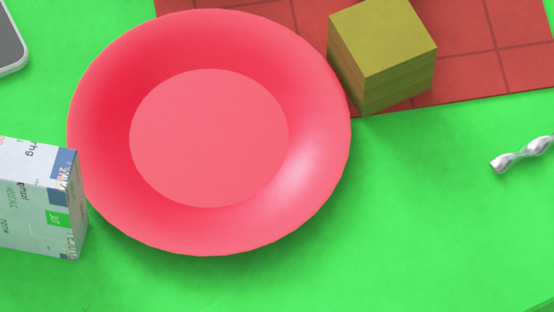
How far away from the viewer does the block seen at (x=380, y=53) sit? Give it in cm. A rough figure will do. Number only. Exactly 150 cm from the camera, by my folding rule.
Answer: 150
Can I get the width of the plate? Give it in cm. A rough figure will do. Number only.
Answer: 21
